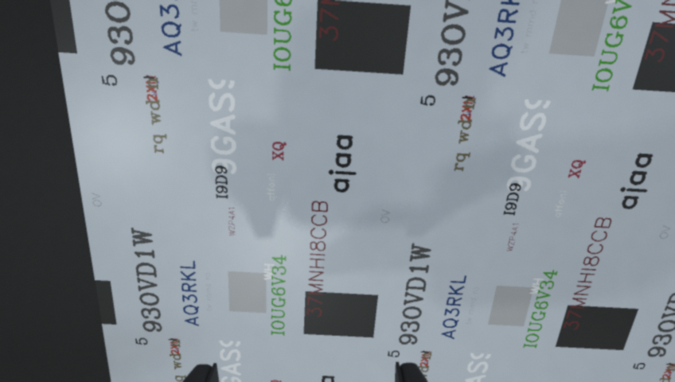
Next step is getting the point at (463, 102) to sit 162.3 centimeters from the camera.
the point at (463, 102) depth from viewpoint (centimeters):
14.1
